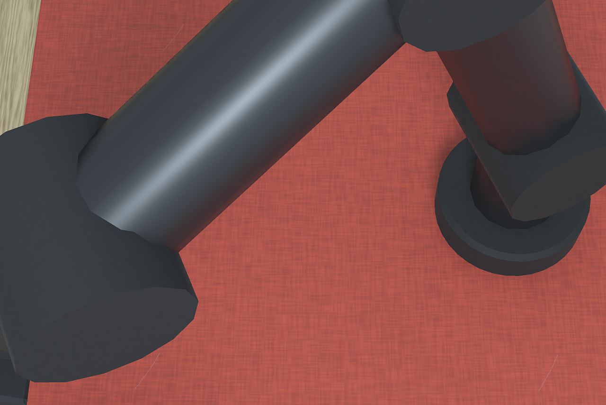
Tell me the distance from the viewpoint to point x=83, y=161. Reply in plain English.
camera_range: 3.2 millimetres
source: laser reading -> 3.2 millimetres can't be right. It looks like about 478 millimetres.
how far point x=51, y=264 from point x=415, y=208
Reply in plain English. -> approx 424 millimetres
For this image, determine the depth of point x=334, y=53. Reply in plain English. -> Its depth is about 457 millimetres.
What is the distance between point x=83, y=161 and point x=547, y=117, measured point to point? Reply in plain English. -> I'd say 284 millimetres.
